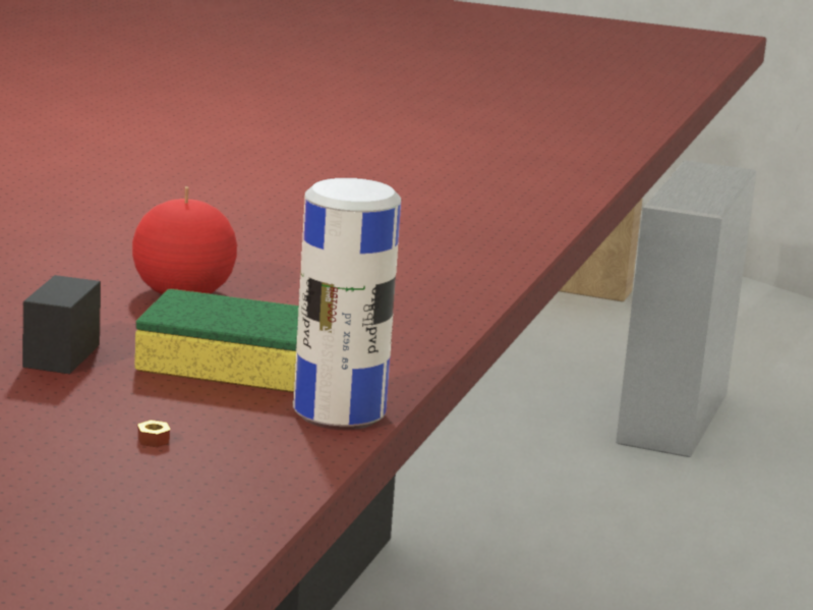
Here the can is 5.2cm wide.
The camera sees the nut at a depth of 115.9cm.
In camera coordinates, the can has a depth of 116.4cm.
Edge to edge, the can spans 5.2cm.
